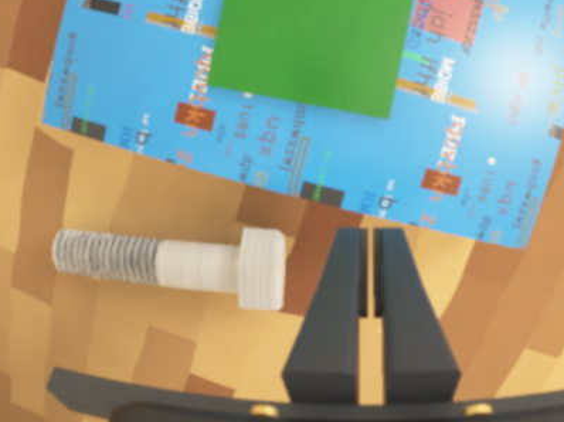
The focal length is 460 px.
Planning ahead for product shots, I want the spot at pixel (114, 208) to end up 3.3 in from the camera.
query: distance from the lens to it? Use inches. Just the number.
7.9
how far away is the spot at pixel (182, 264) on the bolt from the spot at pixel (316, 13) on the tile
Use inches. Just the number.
4.2
